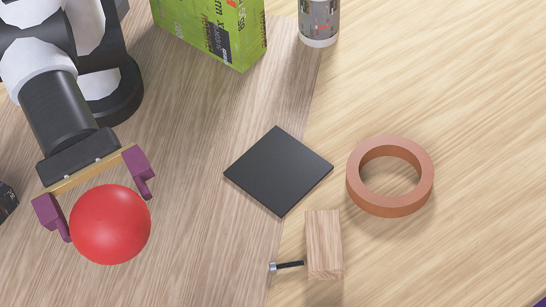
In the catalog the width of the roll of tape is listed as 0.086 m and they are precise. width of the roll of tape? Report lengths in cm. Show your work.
True size: about 8.6 cm (as stated)
No estimate is needed, so the answer is 8.6 cm.
